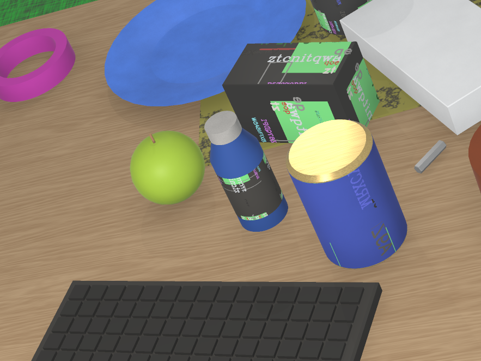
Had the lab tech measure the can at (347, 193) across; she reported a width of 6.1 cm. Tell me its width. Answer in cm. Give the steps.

Actual span = 6.1 cm (your figure)
There's nothing to calculate: the width is 6.1 cm.
